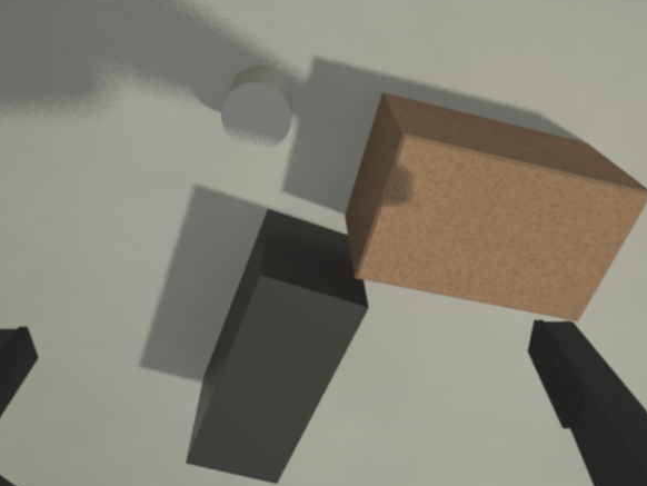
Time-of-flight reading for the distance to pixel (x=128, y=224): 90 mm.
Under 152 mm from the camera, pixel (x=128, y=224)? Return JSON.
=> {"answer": true}
